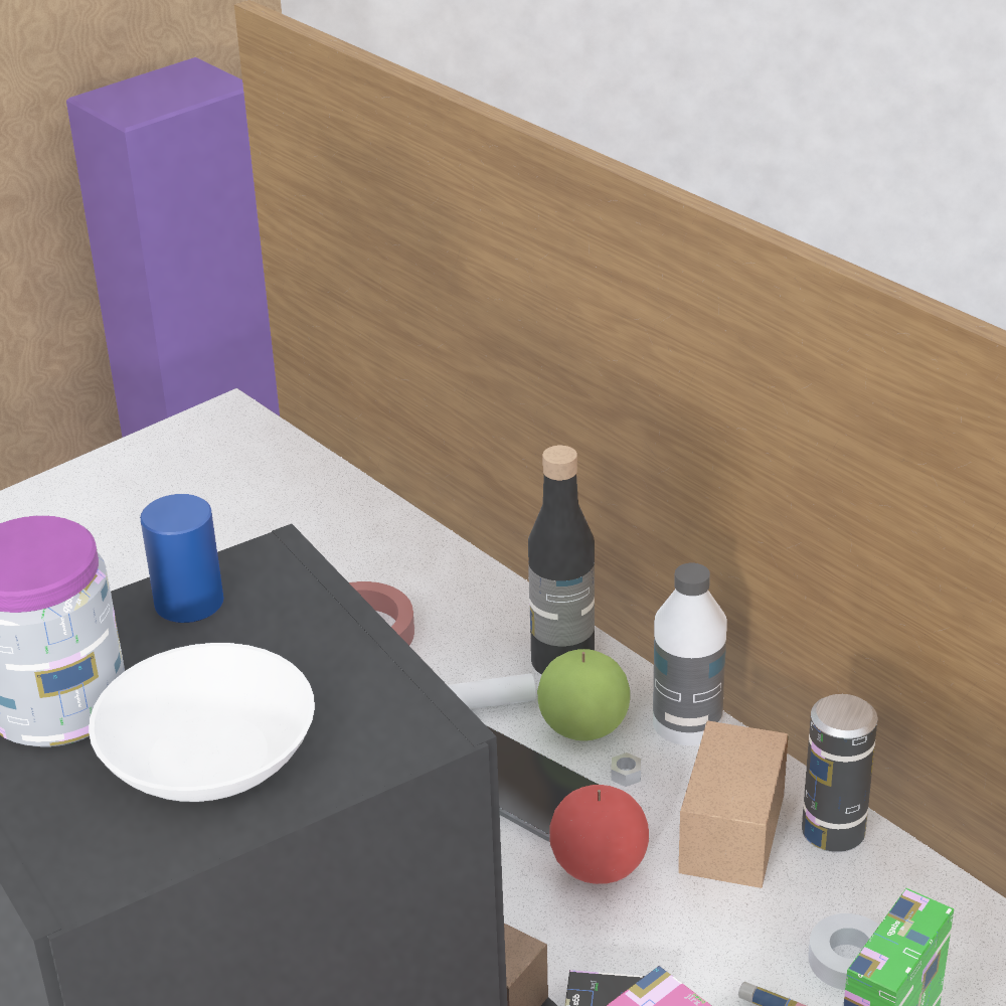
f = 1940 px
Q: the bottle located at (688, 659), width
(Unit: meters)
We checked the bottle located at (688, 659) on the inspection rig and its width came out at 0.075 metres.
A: 0.075 metres
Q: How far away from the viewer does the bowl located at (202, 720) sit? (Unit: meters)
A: Approx. 1.44 metres
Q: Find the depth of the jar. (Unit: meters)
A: Approx. 1.364 metres
